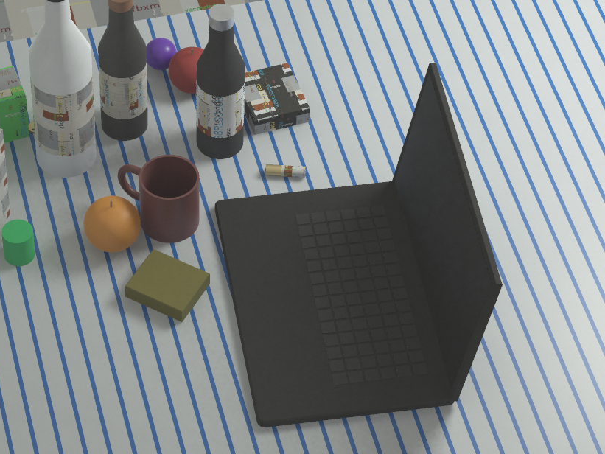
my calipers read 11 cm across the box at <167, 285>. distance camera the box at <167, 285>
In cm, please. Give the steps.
Actual size ≈ 11.0 cm (as stated)
Endpoints: (136, 271), (198, 299)
Apparent size = √((198 − 136)² + (299 − 271)²) = 68 px
Focal length ≈ 2290 px
Depth = focal length × actual size ÷ apparent size = 2290 × 11.0 ÷ 68 = 370.4 cm
